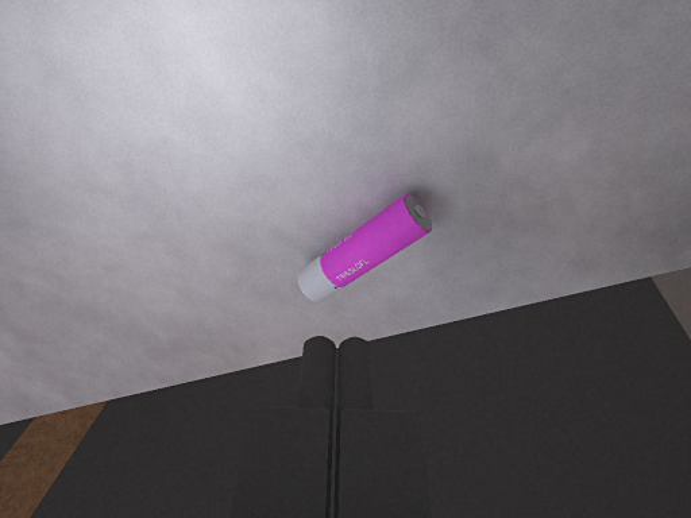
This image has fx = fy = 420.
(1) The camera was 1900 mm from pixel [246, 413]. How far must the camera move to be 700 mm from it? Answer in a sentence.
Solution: Going by the figure you gave, it's 1200 mm.
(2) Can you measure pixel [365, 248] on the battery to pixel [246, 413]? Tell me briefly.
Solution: 1912 mm
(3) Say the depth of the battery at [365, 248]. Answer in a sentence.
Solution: That's 184 mm.
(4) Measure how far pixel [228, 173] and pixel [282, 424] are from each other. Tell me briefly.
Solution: 121 mm
